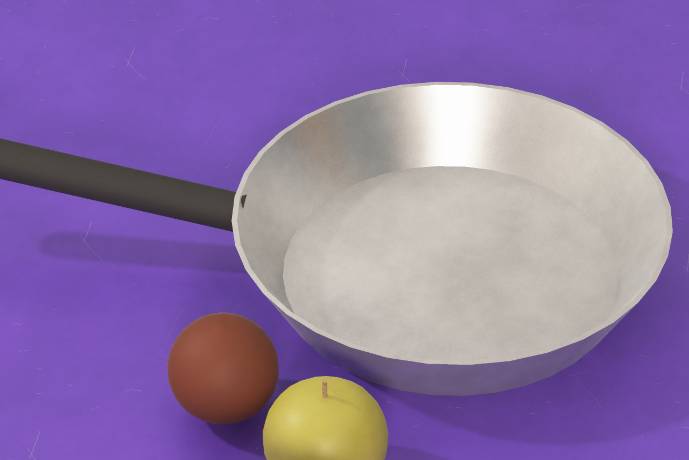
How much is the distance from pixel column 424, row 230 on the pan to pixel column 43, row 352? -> ~0.23m
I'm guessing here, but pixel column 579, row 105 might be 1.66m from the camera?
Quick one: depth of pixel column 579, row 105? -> About 1.52m from the camera.
